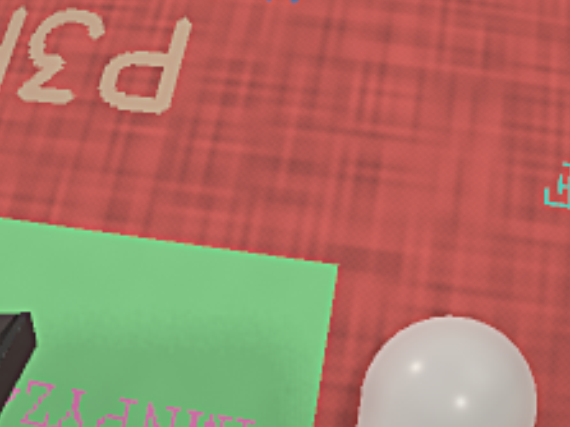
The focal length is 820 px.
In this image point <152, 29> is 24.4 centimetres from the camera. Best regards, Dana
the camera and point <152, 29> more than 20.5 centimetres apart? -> Yes.
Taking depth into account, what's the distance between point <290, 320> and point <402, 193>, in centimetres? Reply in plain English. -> It comes to 4.6 centimetres.
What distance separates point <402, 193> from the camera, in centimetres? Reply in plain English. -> 21.9 centimetres from the camera.
